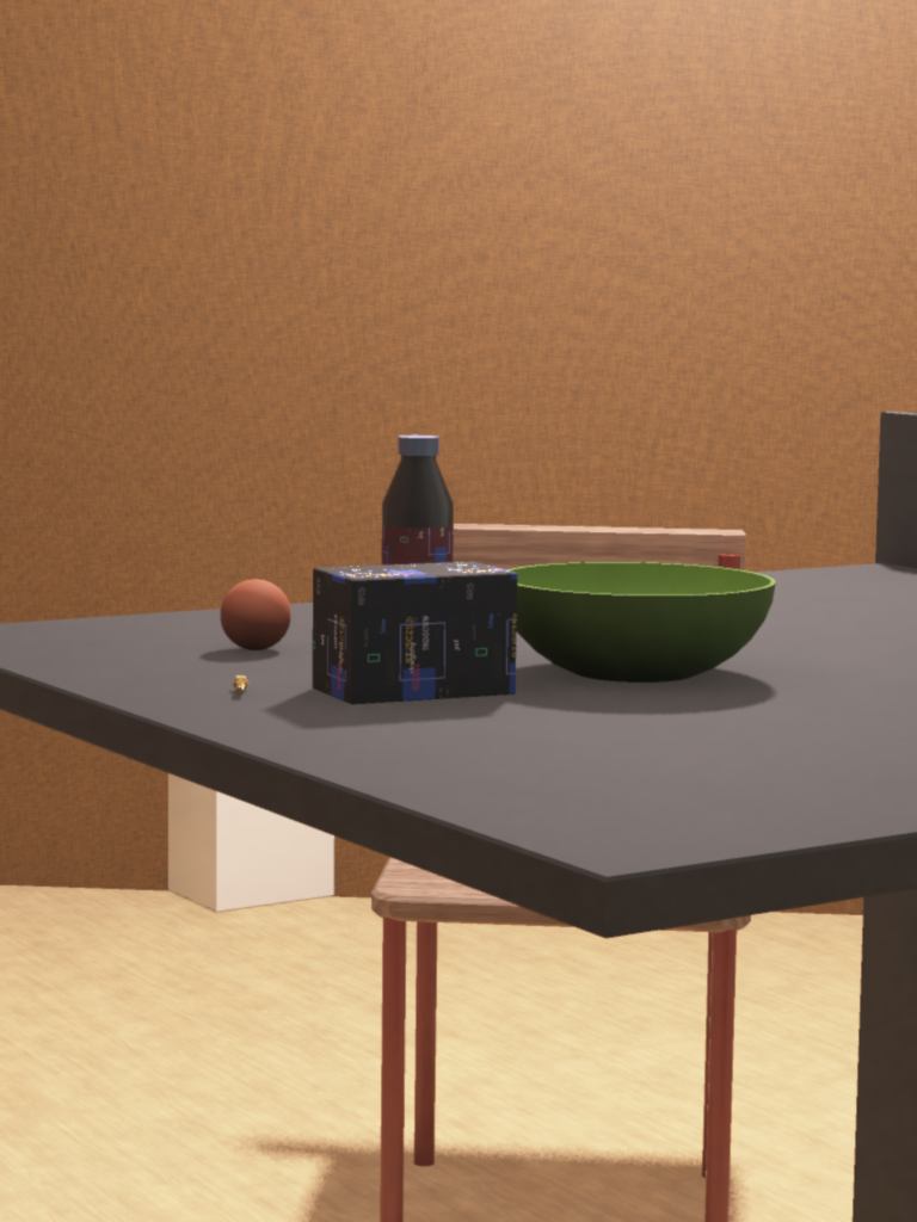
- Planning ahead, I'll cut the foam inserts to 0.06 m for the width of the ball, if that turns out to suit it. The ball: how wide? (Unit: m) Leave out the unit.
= 0.05
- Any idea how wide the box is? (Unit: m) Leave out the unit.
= 0.09
